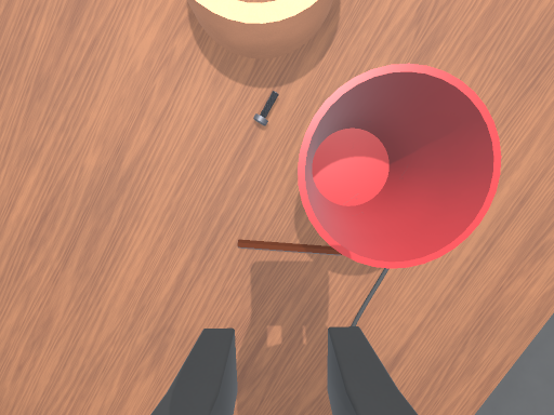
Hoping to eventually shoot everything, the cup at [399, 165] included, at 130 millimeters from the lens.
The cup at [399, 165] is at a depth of 181 millimeters.
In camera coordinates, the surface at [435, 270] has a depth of 209 millimeters.
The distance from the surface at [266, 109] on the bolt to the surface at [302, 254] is 103 millimeters.
